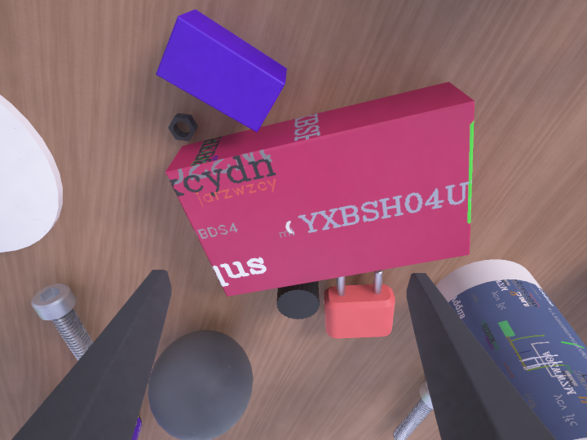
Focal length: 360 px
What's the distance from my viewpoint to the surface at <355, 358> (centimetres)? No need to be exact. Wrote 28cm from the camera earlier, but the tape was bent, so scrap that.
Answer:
24
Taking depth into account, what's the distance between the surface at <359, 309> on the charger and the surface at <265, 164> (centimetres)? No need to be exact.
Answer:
10
